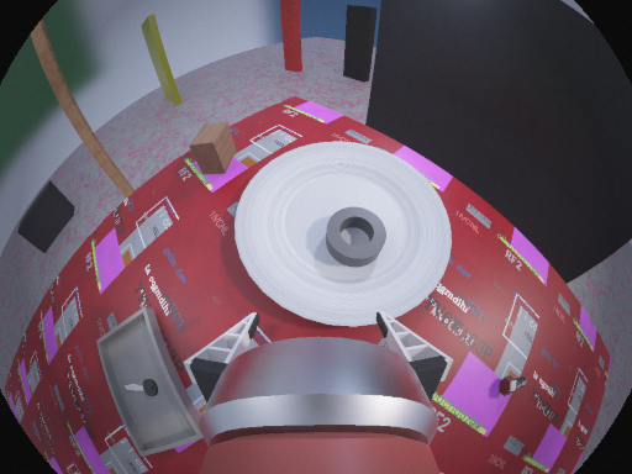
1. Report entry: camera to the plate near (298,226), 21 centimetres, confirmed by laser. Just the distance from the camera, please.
21 centimetres.
